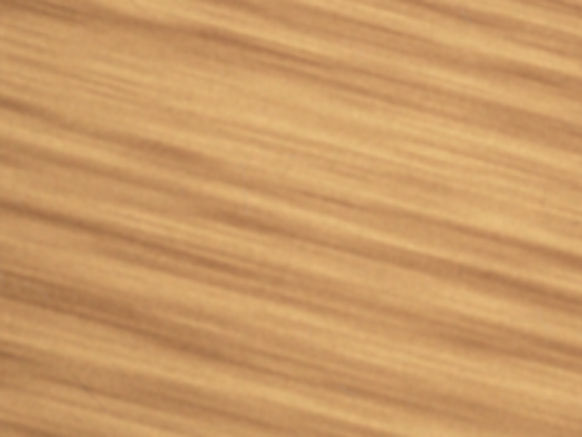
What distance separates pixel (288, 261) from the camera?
27.2 cm
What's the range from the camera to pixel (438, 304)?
26.2 cm
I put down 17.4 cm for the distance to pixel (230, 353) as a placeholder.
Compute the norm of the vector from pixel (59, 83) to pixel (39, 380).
11.2 cm
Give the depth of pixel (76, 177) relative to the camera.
29 cm
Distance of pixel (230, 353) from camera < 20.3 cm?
nope
